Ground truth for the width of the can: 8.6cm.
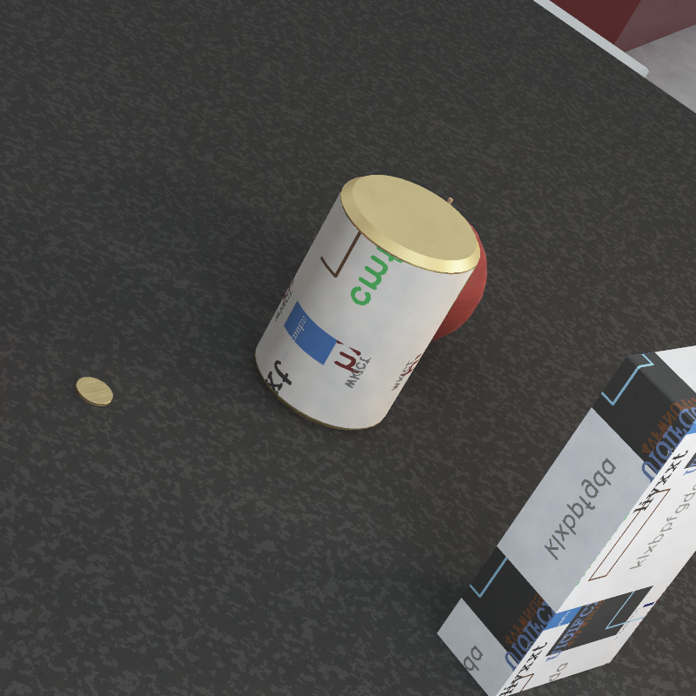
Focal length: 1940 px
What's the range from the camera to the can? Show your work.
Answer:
True size = 8.6 cm (your figure)
Edges: (301, 265), (429, 341)
Size in the image = sqrt((429 - 301)^2 + (341 - 265)^2) = 149 px
Depth = focal length * true size / size in the image = 1940 * 8.6 / 149 = 112.0 cm
